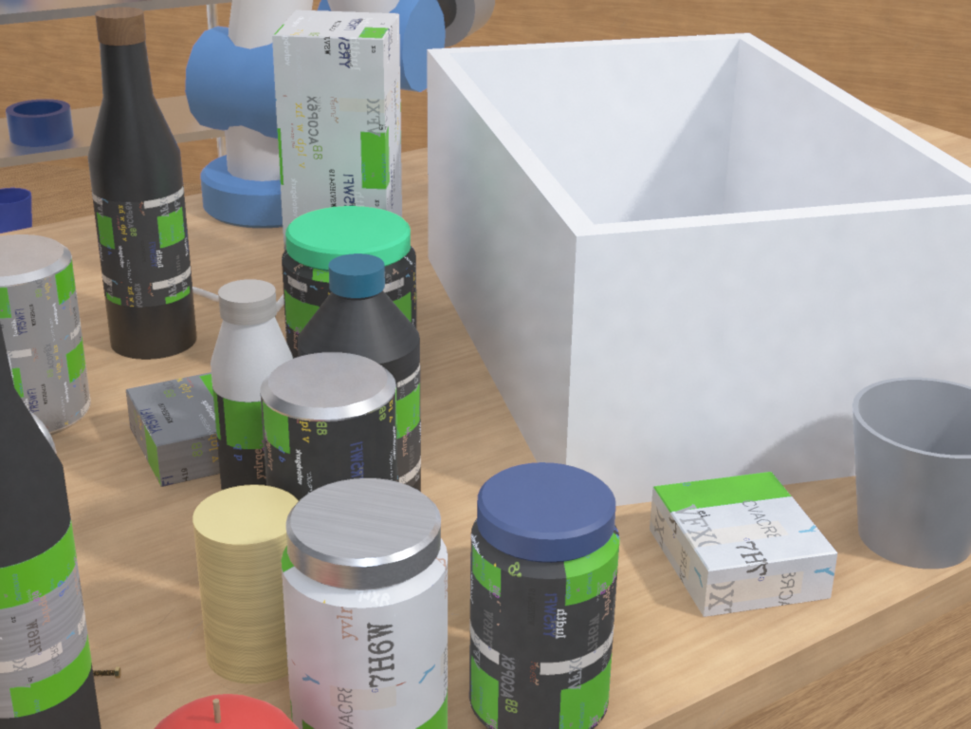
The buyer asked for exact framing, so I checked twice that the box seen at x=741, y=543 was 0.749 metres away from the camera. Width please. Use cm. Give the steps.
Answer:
Depth ≈ 74.9 cm, as given
Opposite edges: (664, 553), (818, 531)
Size in the image = √((818 − 664)² + (553 − 531)²) = 156 px
Focal length ≈ 1410 px
True size = depth × size in the image / focal length = 74.9 × 156 / 1410 = 8.3 cm
